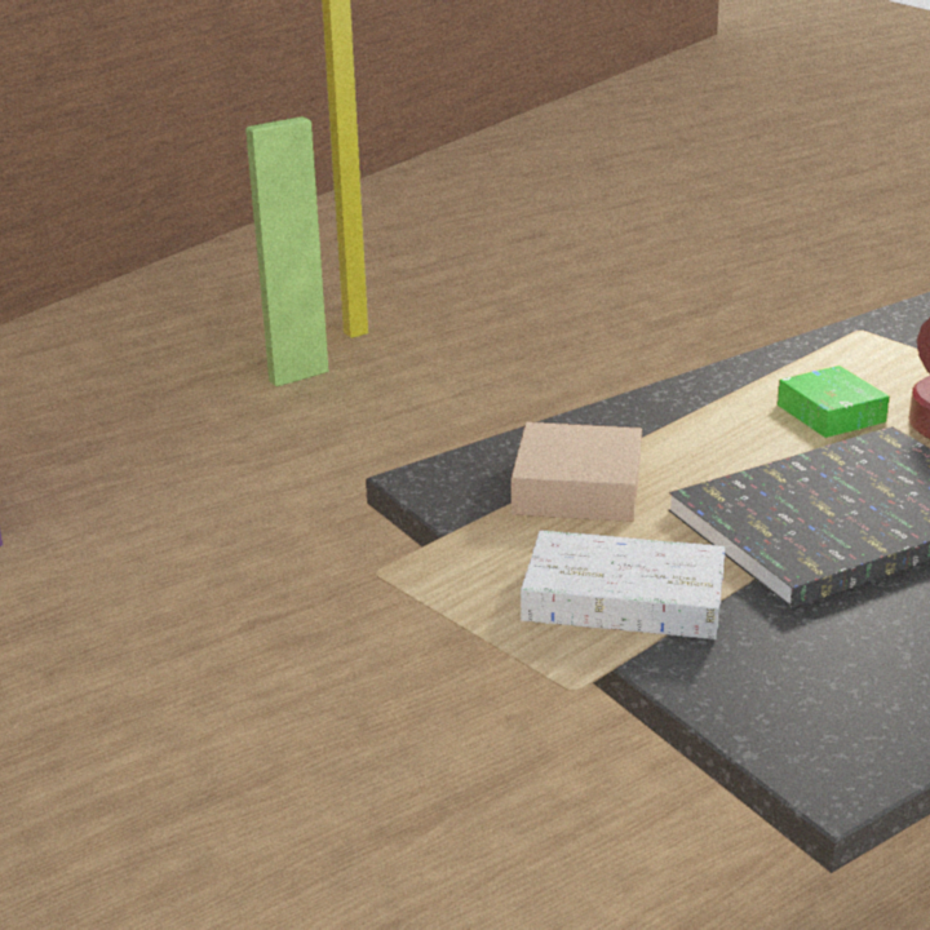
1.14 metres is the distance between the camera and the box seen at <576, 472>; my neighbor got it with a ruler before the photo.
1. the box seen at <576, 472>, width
0.09 metres.
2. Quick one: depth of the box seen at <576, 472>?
1.14 metres.
